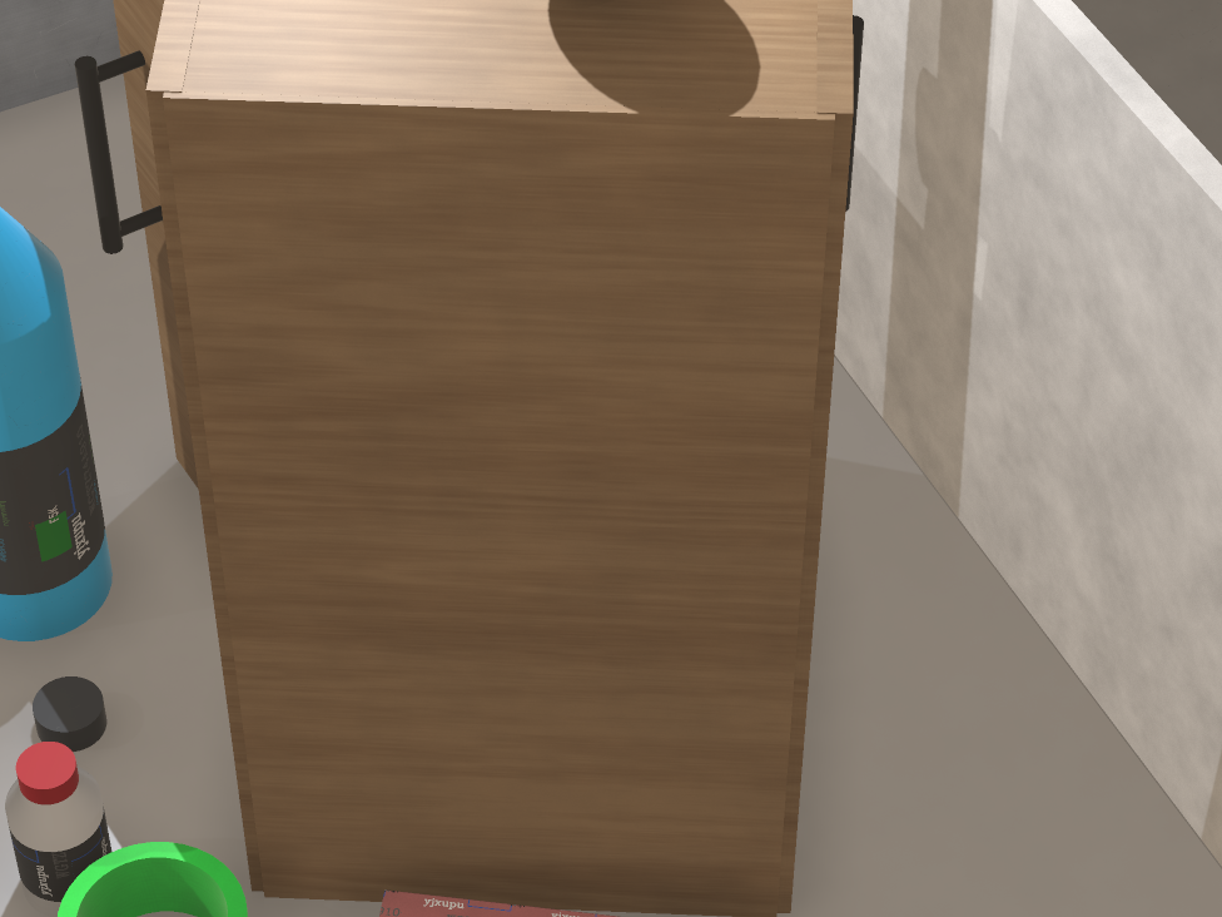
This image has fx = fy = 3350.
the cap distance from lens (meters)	1.8
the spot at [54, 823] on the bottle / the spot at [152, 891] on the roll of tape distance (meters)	0.07
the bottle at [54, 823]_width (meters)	0.05
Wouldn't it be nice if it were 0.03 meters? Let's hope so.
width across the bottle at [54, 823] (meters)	0.05
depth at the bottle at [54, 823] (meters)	1.68
